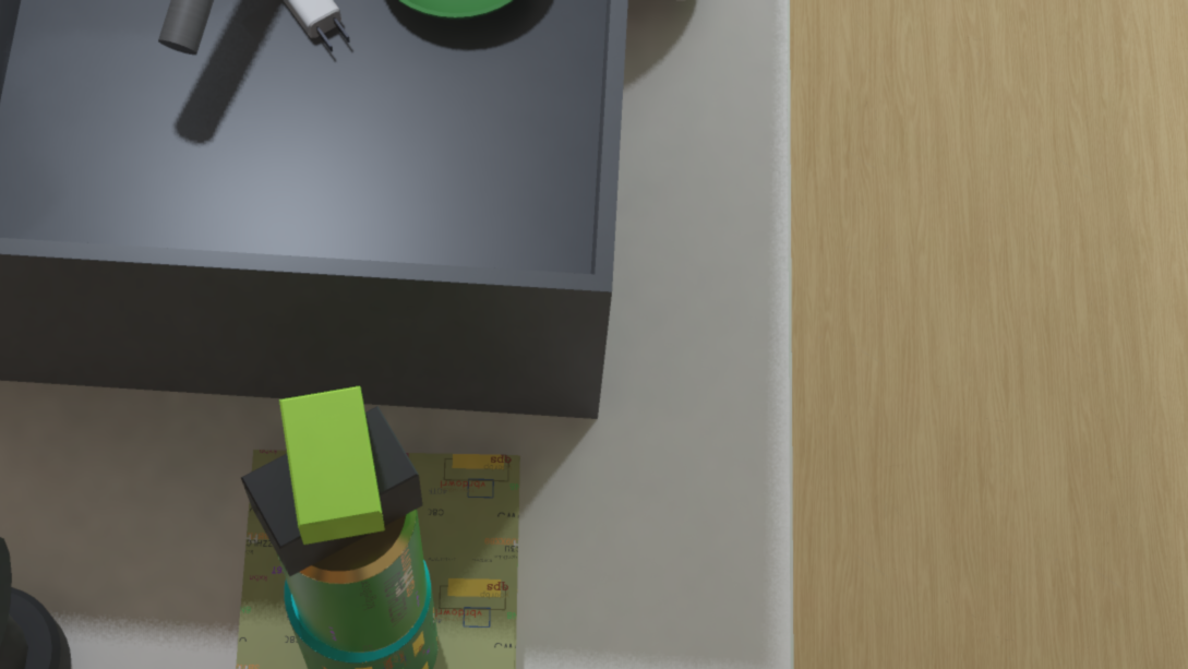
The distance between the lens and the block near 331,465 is 766 millimeters.
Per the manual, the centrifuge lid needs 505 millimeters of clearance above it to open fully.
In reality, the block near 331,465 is 34 millimeters wide.
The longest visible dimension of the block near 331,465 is 61 millimeters.
